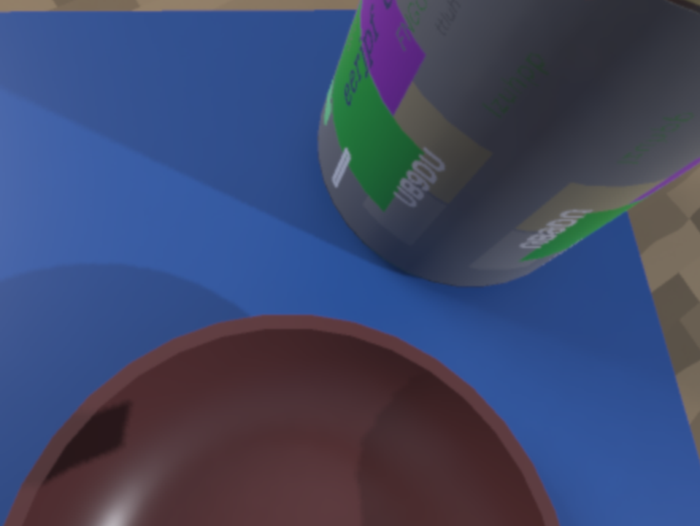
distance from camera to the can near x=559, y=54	9.2 cm
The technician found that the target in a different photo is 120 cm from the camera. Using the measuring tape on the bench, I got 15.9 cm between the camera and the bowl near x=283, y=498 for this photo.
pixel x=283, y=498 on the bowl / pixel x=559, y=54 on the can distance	11.2 cm
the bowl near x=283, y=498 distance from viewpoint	15.9 cm
